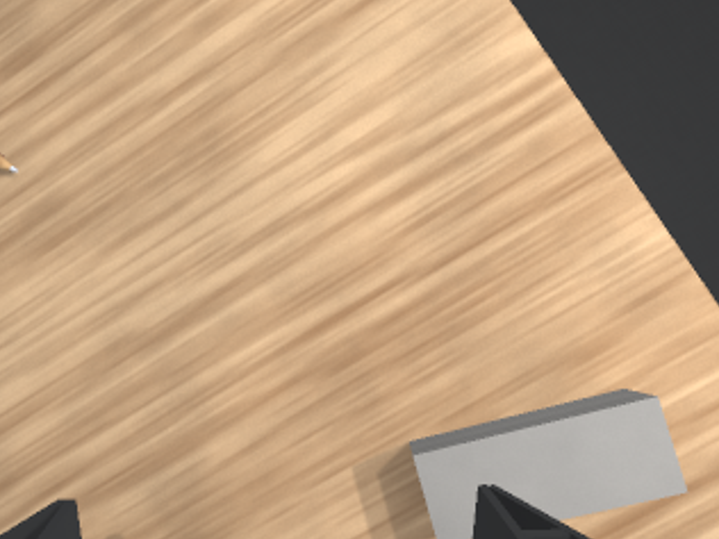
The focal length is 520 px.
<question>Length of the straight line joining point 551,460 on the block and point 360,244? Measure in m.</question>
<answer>0.101</answer>
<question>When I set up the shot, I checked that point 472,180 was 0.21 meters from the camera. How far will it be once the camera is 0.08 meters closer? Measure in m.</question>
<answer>0.13</answer>
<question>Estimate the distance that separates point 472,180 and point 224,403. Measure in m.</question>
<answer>0.131</answer>
